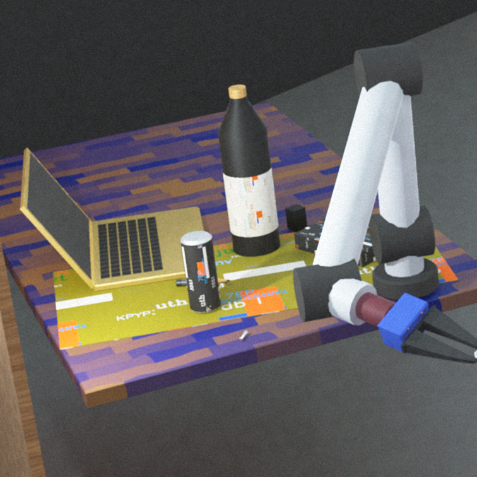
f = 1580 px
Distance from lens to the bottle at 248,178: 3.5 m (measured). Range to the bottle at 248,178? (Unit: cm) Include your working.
Depth ≈ 350.0 cm (given)
So the depth is 350.0 cm.
